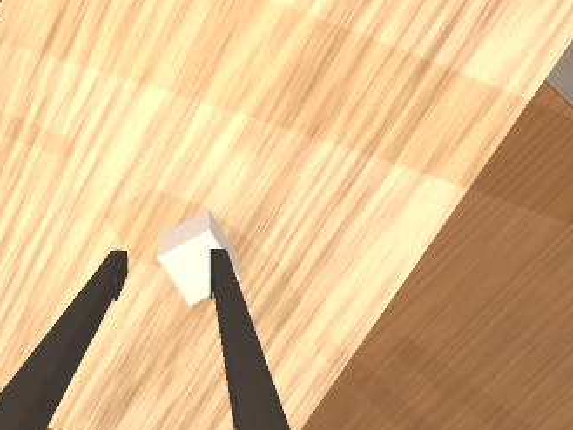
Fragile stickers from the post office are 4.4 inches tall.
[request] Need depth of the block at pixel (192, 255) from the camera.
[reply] 7.9 inches
